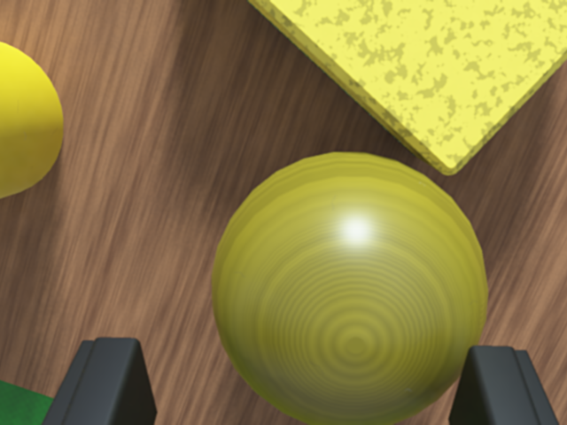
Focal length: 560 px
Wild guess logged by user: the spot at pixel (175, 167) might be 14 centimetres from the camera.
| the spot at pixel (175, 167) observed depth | 17 centimetres. |
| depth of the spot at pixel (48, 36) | 17 centimetres. |
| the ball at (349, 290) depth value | 11 centimetres. |
